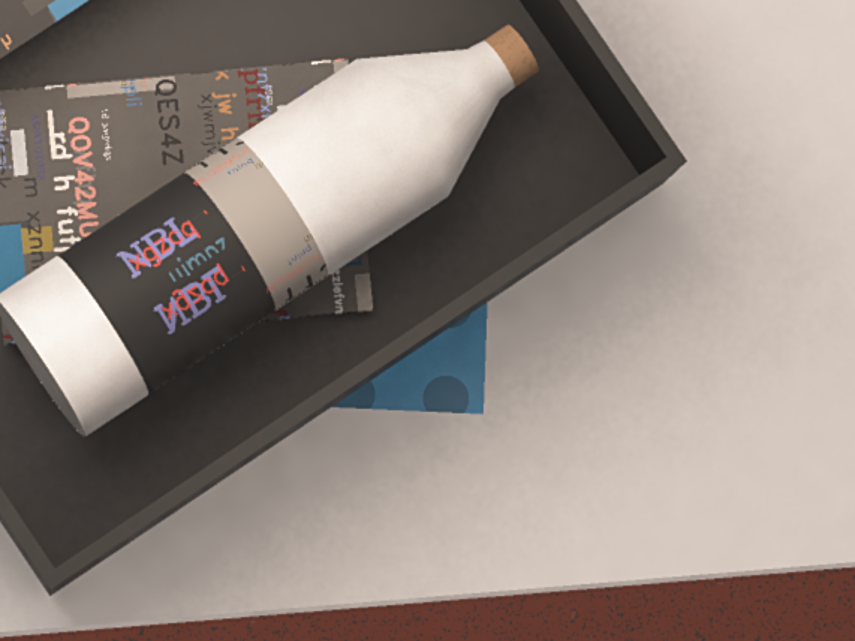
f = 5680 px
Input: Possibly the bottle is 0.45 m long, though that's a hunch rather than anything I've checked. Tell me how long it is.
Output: 0.32 m
